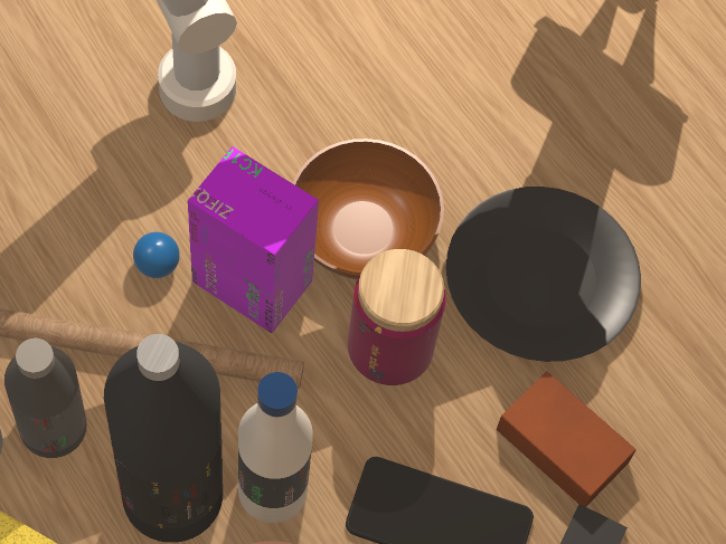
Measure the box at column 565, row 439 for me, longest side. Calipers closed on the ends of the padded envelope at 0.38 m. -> ~0.11 m
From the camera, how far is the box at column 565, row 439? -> ~1.55 m
